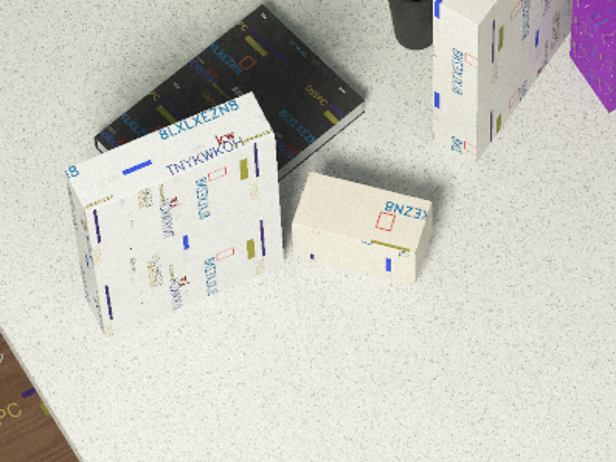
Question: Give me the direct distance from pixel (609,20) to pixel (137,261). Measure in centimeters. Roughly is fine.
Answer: 55 centimetres

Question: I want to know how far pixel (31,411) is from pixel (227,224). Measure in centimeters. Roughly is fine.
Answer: 107 centimetres

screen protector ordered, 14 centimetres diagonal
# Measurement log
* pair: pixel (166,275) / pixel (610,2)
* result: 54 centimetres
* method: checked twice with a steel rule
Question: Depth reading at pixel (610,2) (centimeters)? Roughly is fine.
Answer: 436 centimetres

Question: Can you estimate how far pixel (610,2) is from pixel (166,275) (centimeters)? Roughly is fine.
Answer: 54 centimetres

